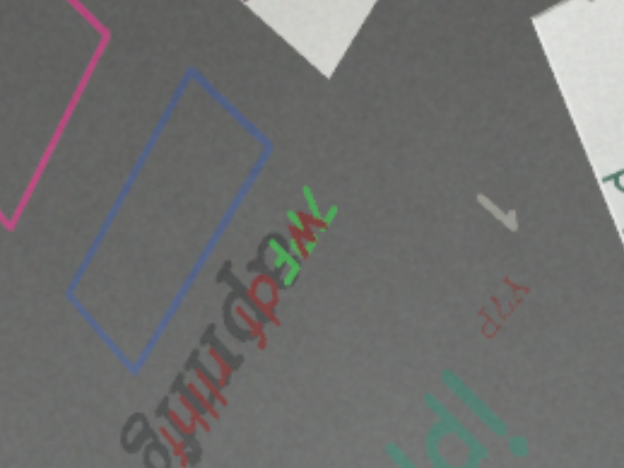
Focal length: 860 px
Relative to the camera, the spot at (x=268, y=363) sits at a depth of 240 millimetres.
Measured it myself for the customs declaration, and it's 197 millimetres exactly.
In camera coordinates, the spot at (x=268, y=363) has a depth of 197 millimetres.
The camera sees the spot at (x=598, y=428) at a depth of 153 millimetres.
